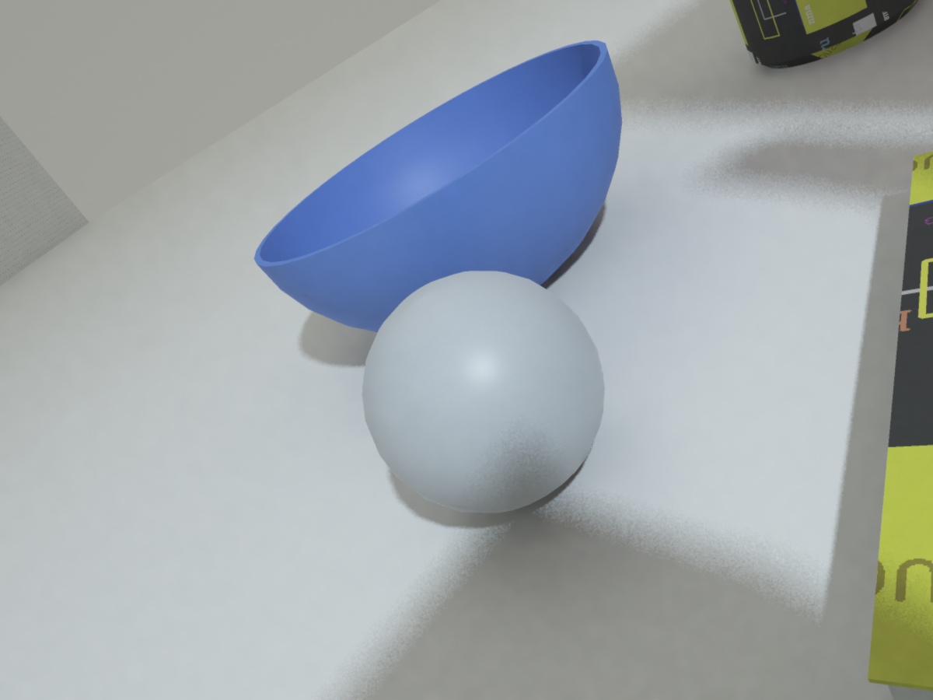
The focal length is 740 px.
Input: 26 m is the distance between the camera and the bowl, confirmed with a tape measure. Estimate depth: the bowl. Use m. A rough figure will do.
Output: That 26 m doesn't fit this picture. I'd estimate 0.26 m.
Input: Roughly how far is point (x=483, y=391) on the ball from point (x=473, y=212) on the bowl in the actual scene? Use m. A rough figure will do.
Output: I'd say 0.1 m.
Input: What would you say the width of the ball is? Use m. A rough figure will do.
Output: Around 0.06 m across.
